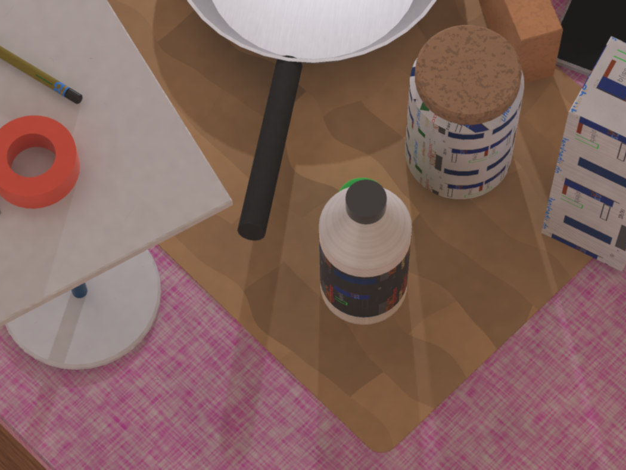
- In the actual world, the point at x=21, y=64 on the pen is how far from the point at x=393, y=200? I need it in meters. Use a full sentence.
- The distance from the point at x=21, y=64 on the pen to the point at x=393, y=200 is 0.3 meters.
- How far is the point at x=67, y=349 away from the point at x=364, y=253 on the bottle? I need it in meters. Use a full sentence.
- Between the point at x=364, y=253 on the bottle and the point at x=67, y=349, the distance is 0.26 meters.
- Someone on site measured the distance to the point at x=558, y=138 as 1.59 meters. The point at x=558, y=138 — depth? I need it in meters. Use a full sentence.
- The distance from the camera to the point at x=558, y=138 is 1.59 meters.
